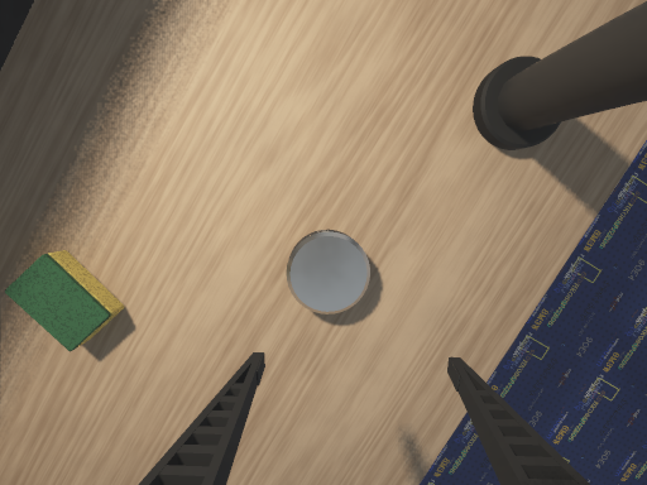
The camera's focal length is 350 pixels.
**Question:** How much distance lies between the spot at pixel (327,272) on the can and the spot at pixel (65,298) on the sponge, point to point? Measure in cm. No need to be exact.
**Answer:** 26 cm

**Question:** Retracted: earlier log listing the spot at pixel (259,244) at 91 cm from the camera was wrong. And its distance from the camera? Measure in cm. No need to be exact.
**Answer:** 38 cm

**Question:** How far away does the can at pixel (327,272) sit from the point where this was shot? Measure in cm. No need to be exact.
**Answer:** 35 cm

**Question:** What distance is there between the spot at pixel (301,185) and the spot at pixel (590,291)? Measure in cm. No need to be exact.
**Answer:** 151 cm

